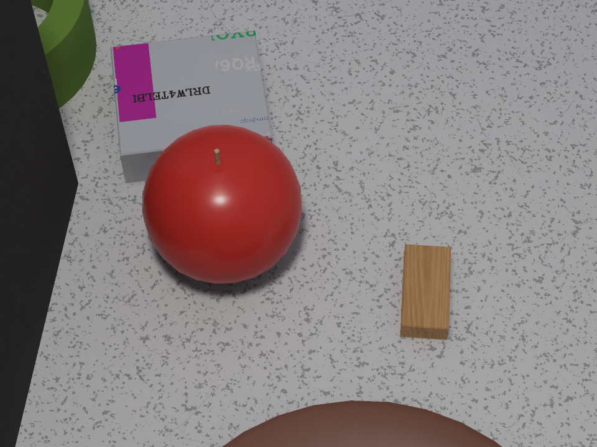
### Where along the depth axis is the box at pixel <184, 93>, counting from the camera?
0.756 m

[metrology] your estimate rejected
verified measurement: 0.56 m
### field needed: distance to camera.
0.56 m

